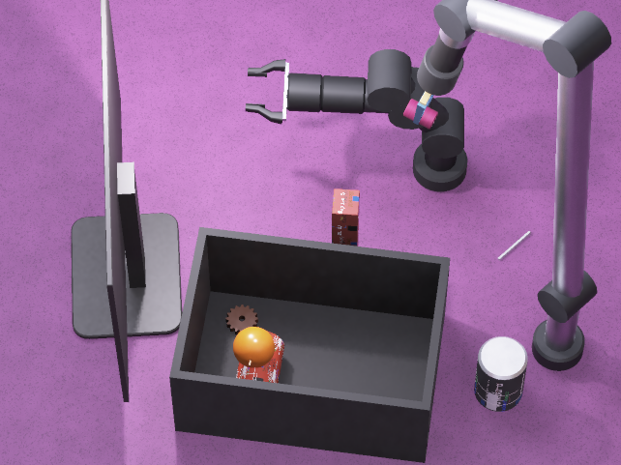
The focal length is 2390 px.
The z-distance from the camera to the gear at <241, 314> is 3.69 meters.
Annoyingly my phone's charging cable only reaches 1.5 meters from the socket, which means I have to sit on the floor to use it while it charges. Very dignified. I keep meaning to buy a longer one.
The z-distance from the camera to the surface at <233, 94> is 3.93 meters.
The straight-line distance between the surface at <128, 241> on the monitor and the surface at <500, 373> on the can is 0.6 meters.
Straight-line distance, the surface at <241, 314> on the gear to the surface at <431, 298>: 0.3 meters.
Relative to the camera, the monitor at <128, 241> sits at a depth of 3.6 meters.
